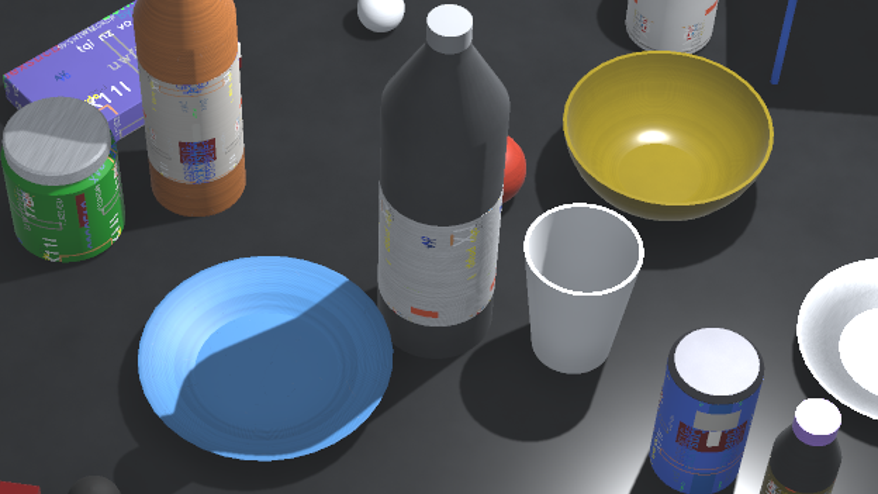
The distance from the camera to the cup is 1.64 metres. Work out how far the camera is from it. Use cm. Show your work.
Depth = 164.0 cm (as stated)
So the depth is 164.0 cm.
